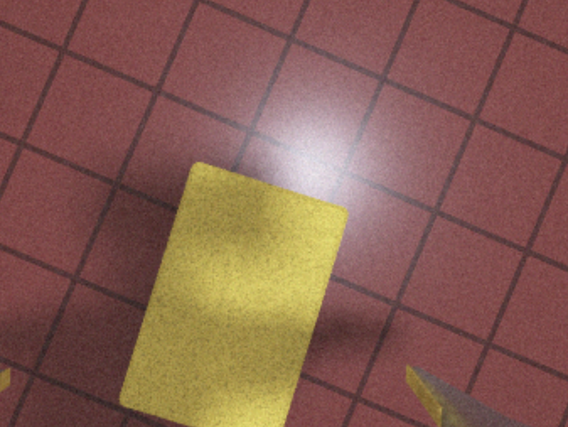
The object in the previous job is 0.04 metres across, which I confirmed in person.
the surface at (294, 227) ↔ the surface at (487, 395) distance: 0.133 metres
